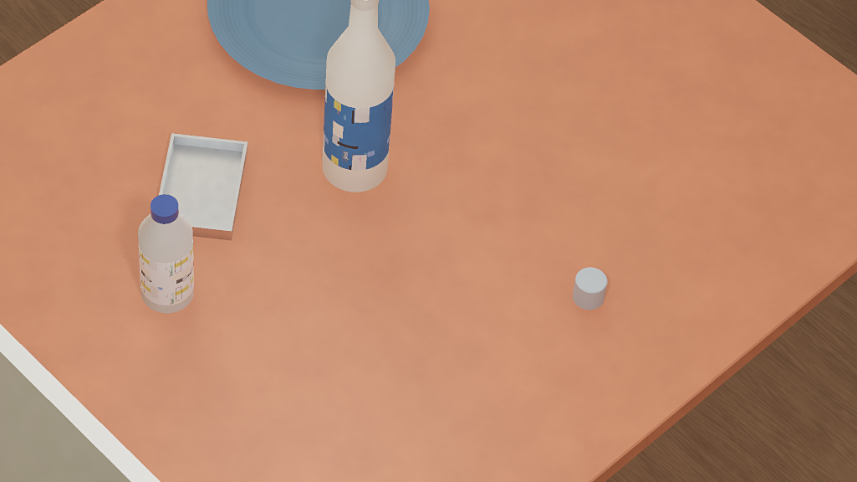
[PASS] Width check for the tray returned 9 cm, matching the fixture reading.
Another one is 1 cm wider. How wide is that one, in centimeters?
10 cm.
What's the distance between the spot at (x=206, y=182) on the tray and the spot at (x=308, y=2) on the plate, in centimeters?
30 cm.
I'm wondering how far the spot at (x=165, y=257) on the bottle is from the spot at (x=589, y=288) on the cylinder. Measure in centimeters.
47 cm.
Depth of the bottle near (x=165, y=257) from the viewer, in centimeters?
274 cm.
